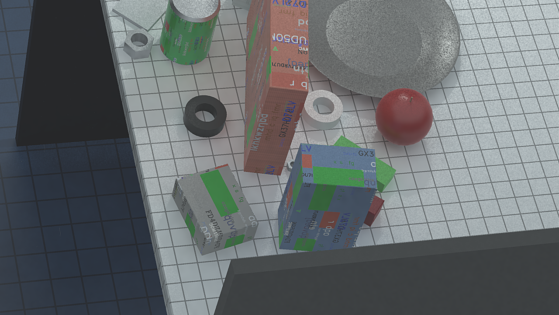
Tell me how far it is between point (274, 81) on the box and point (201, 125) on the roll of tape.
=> 0.7 feet
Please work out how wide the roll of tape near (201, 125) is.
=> 0.2 feet
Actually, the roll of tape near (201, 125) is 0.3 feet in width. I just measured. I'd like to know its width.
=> 0.3 feet
